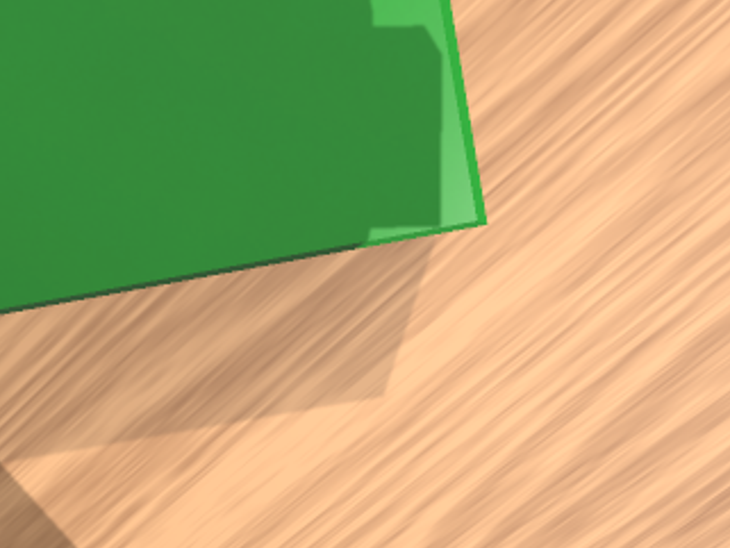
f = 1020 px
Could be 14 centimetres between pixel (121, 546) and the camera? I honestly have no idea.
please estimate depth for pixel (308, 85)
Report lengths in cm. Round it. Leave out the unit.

12

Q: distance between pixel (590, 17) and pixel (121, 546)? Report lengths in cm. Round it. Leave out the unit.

13

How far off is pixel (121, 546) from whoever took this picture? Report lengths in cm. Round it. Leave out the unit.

19

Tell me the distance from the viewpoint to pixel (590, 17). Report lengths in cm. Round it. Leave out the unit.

15

